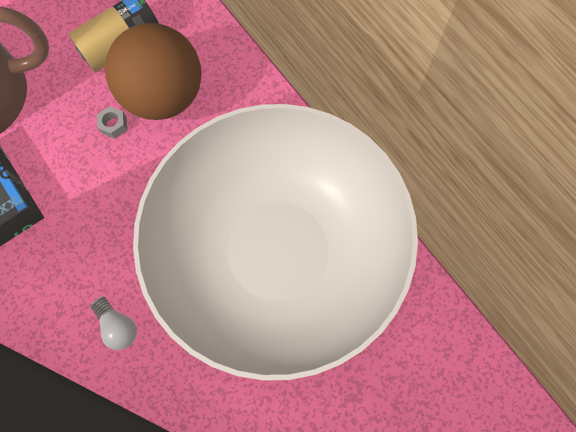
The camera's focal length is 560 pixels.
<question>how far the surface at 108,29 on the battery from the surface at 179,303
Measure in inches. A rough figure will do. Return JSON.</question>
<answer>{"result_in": 8}</answer>
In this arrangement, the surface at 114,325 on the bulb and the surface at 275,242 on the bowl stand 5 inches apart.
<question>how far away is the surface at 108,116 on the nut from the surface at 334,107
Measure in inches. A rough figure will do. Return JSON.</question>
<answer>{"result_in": 18}</answer>
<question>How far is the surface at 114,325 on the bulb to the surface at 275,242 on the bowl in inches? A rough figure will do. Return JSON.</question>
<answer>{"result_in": 5}</answer>
